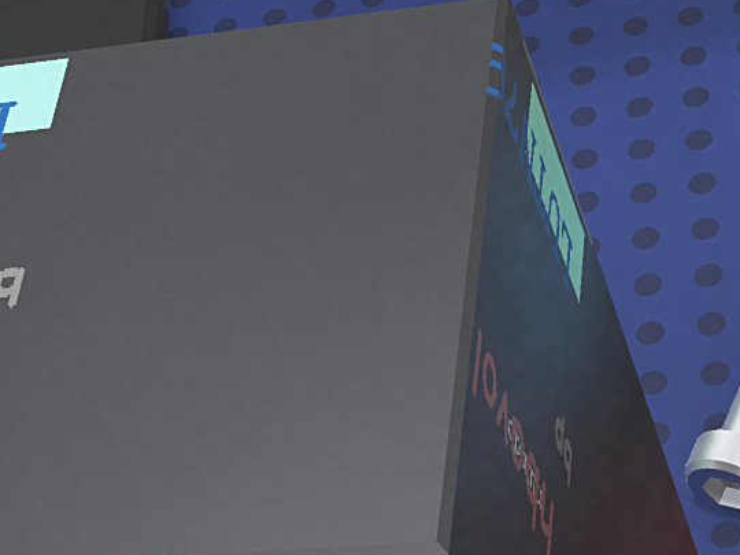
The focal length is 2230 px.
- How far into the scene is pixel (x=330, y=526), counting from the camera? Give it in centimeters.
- Roughly 17.1 cm from the viewpoint.
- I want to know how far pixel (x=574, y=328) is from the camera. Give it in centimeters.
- Close to 21.8 cm.
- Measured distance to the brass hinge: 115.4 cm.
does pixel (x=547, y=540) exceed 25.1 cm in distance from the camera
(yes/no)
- no
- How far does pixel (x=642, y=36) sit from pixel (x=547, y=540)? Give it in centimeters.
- ~23.8 cm
